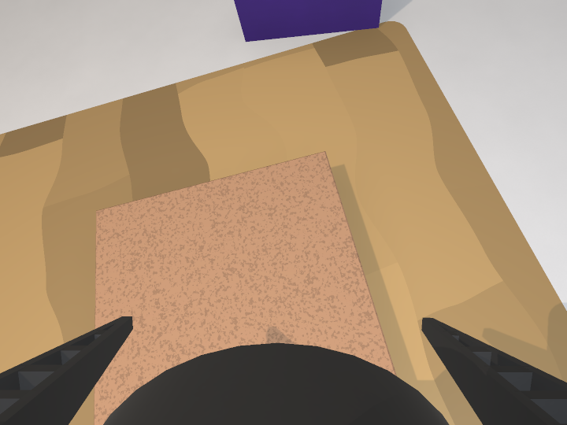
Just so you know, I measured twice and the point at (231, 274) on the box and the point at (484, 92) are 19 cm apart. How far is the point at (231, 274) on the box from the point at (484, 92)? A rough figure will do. 19 cm
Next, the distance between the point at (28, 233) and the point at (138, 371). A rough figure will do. Around 13 cm
